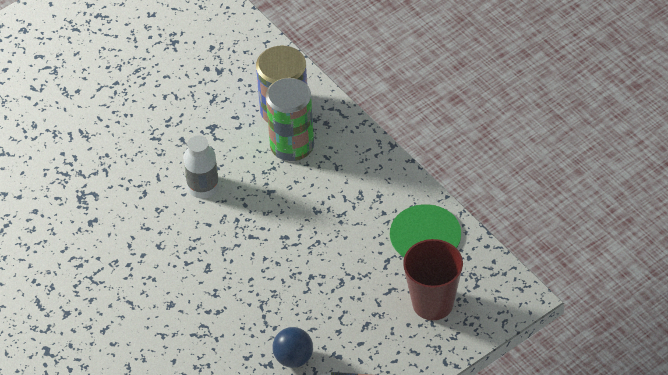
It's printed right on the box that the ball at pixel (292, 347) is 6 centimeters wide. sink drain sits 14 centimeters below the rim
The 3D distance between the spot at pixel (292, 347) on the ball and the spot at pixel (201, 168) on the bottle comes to 36 centimeters.
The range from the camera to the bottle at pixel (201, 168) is 366 centimeters.
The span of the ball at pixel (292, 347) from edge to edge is 6 centimeters.
